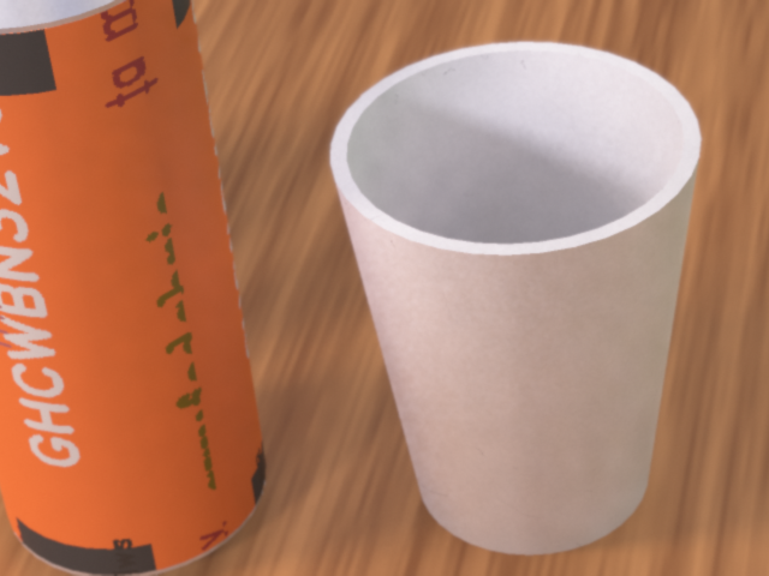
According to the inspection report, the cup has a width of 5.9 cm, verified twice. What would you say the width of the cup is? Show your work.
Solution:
Real size = 5.9 cm (as stated)
There's nothing to calculate: the width is 5.9 cm.
